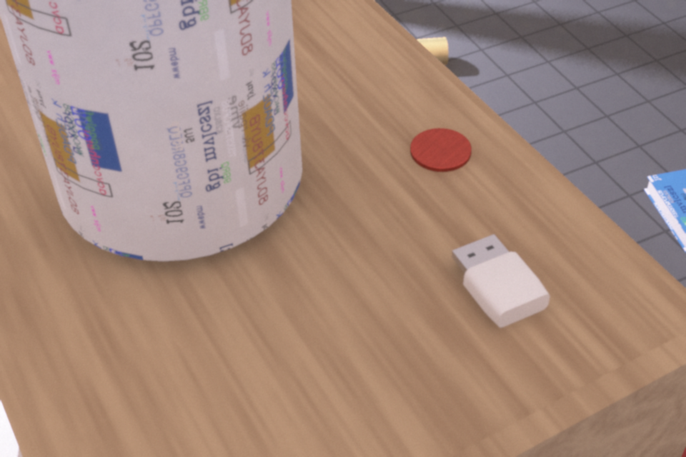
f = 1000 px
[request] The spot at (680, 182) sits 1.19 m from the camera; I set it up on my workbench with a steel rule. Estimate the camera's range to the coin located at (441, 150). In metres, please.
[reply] 0.44
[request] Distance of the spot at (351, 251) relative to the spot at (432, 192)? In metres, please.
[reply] 0.05
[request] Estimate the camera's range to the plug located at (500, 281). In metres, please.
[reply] 0.38
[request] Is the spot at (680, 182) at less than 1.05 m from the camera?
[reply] No
